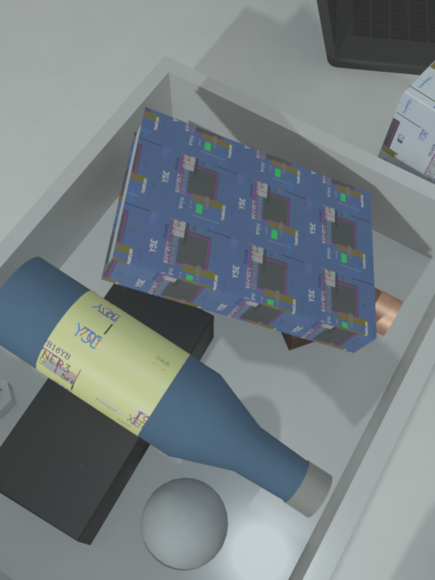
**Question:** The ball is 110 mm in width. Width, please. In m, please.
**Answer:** 0.11m

